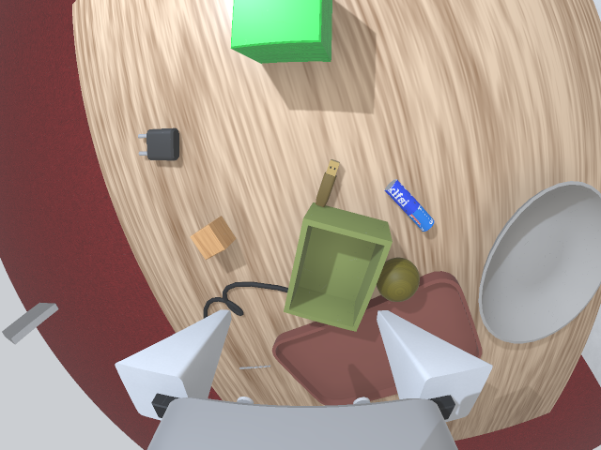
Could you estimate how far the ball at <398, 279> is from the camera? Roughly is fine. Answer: 21 cm
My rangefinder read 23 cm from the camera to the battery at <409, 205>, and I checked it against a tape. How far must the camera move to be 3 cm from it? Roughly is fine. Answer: 20 cm
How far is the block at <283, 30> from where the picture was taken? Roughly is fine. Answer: 15 cm
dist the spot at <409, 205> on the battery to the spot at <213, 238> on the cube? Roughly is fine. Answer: 19 cm
